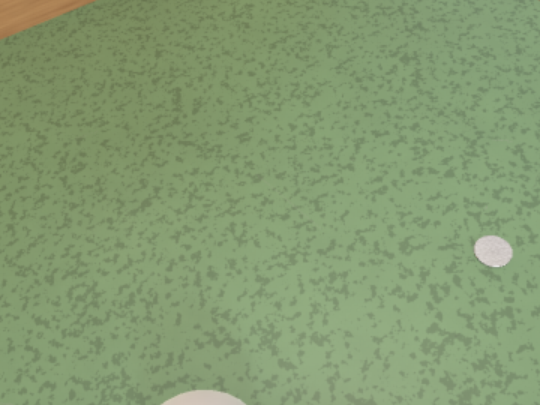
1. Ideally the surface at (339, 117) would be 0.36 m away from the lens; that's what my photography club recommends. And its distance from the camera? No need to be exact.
about 0.38 m
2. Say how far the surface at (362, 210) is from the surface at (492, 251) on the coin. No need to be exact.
about 0.09 m
